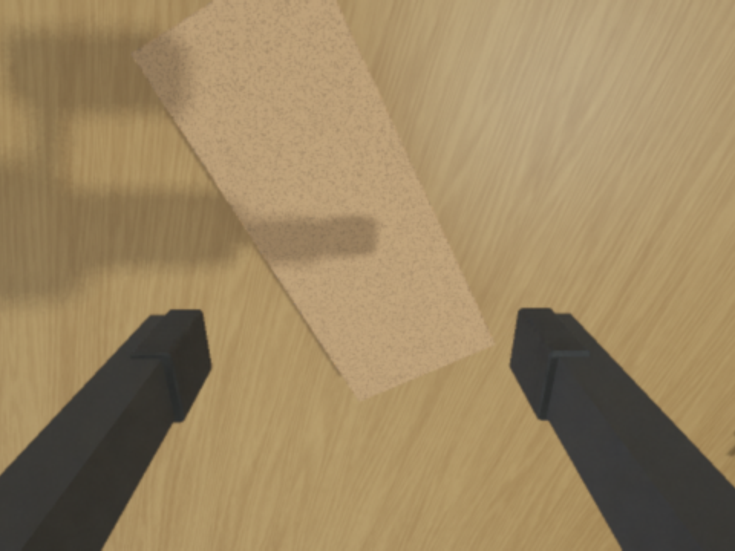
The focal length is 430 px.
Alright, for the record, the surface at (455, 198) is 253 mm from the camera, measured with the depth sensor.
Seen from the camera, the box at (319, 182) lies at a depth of 217 mm.
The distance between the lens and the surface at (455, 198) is 253 mm.
